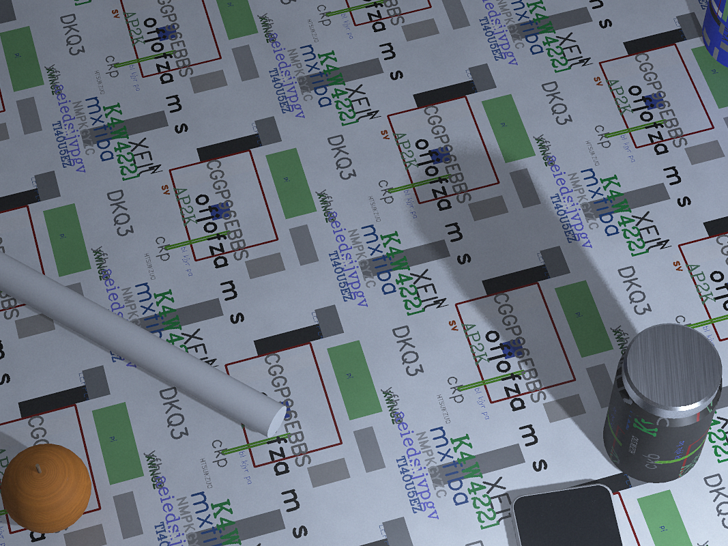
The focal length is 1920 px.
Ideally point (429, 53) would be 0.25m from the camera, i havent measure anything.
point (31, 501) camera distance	1.26m
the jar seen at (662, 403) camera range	1.21m
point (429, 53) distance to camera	1.49m
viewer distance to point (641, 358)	1.23m
